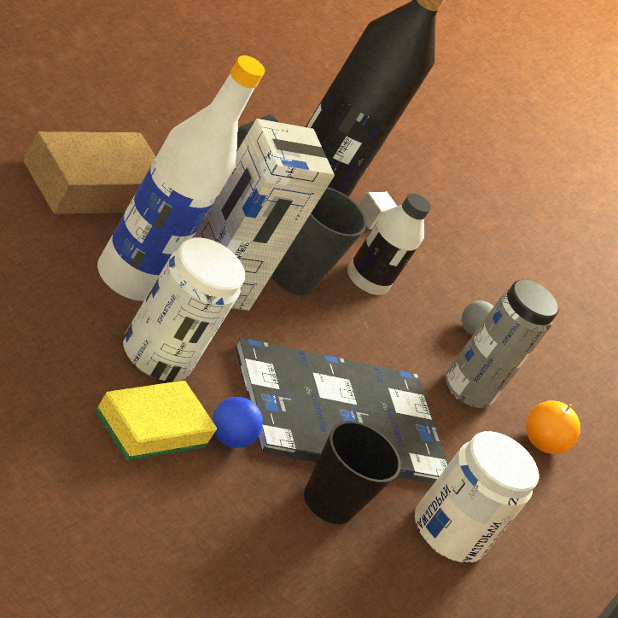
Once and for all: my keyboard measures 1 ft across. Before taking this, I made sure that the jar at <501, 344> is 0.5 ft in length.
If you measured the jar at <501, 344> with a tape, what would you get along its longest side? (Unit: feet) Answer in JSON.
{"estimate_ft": 0.5}
